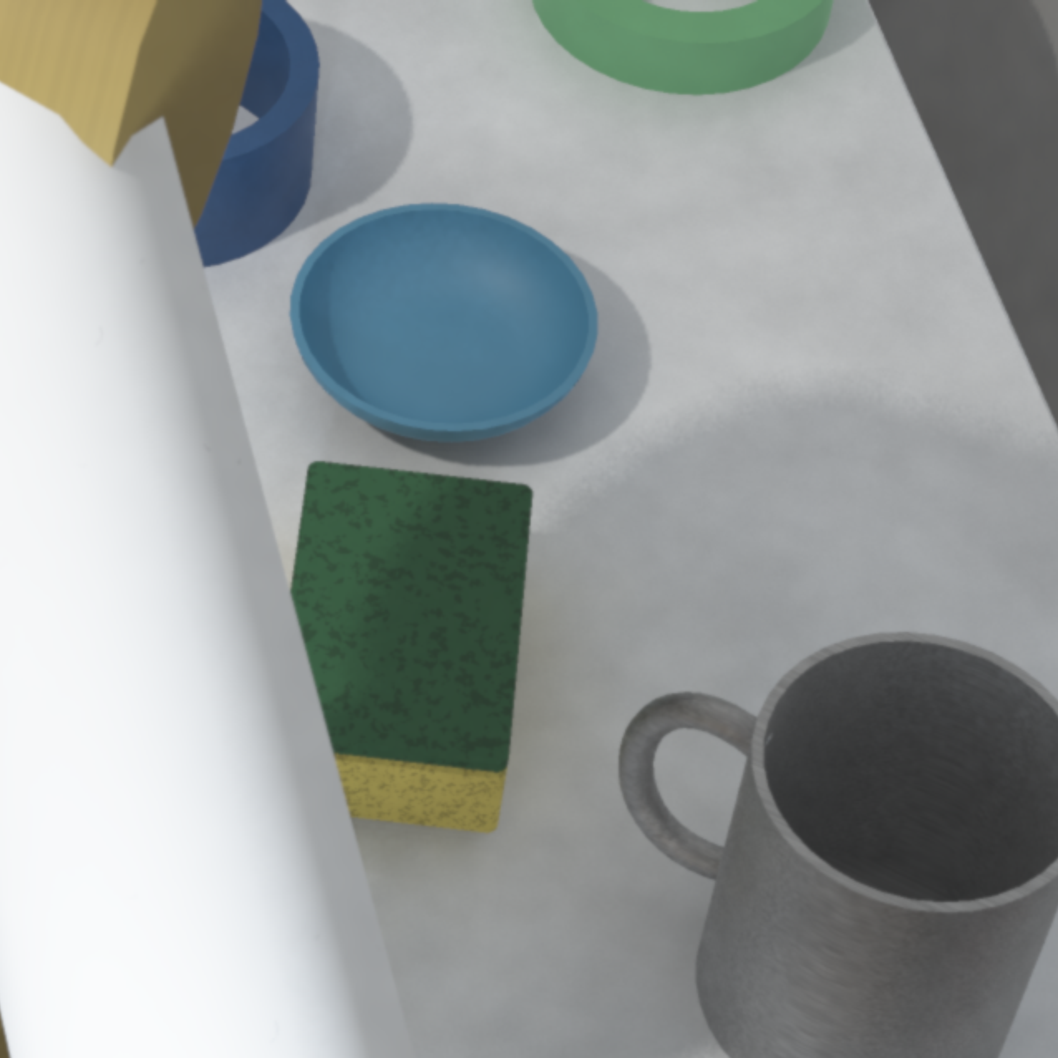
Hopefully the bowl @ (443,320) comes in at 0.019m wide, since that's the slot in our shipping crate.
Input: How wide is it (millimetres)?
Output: 97 millimetres
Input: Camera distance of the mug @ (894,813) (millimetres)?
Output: 1021 millimetres
